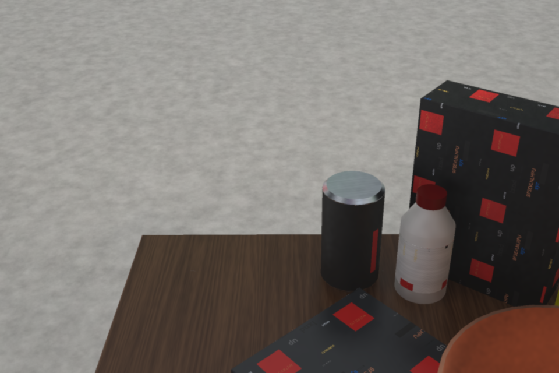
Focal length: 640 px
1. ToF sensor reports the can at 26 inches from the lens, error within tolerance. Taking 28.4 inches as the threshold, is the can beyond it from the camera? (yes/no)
no
